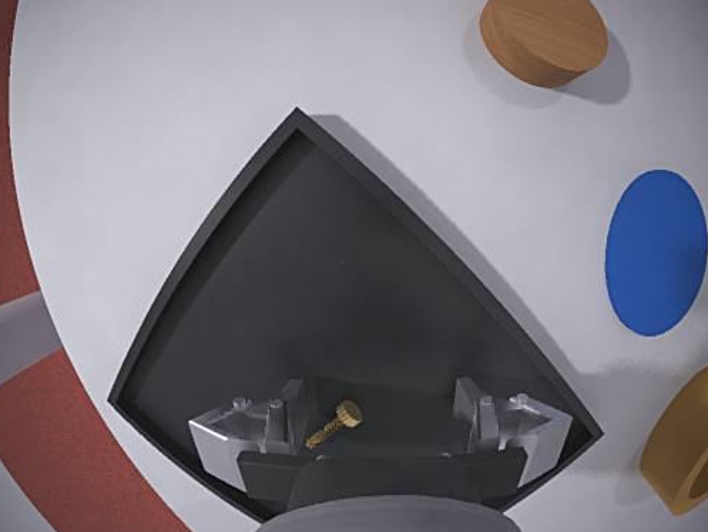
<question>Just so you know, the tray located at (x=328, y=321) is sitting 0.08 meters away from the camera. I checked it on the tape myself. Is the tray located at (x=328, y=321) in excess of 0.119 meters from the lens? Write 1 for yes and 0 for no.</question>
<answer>0</answer>
